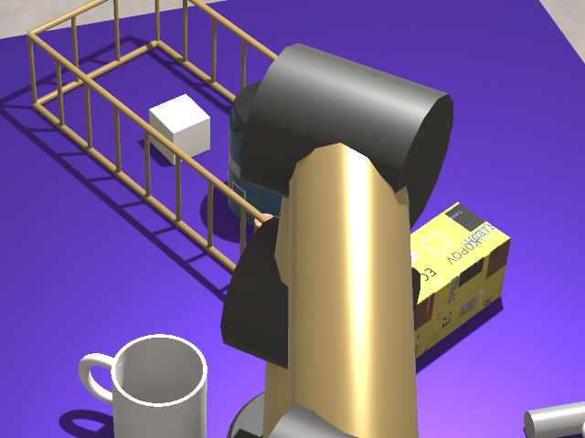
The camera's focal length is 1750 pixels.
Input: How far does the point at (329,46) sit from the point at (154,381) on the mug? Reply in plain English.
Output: 20.8 inches or so.
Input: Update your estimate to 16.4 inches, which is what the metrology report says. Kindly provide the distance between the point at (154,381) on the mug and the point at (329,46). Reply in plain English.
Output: The stated value is 16.4 inches.
